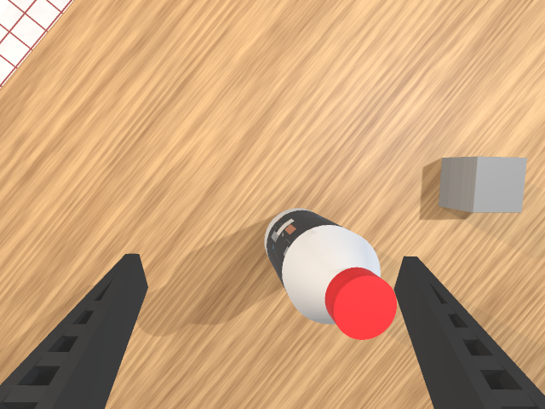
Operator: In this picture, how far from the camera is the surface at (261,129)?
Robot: 27.6 cm
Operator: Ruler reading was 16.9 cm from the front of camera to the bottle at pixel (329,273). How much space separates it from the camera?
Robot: 16.9 cm
